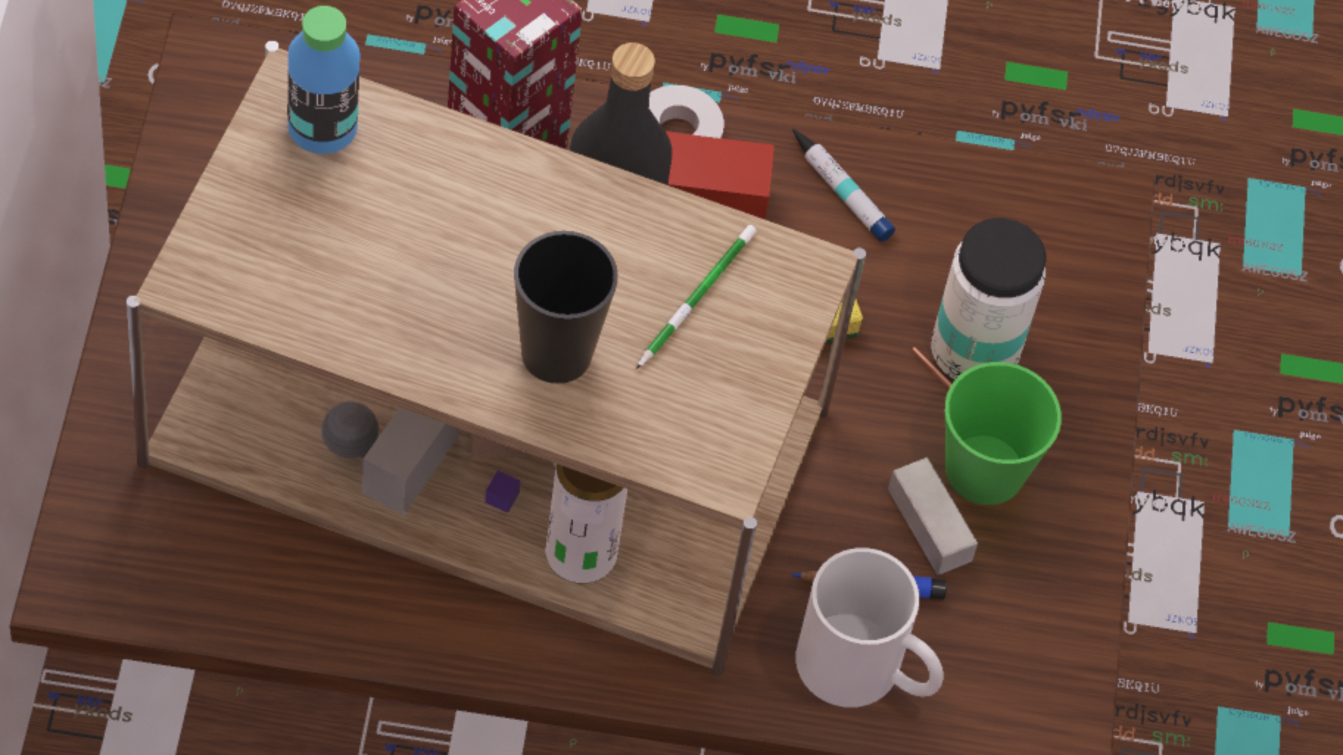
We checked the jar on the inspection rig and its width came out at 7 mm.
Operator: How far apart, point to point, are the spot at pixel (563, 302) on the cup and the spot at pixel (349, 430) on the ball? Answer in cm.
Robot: 25 centimetres
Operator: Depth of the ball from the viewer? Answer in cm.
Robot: 274 centimetres
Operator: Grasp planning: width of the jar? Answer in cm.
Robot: 7 mm can't be right. It looks like about 7 centimetres.
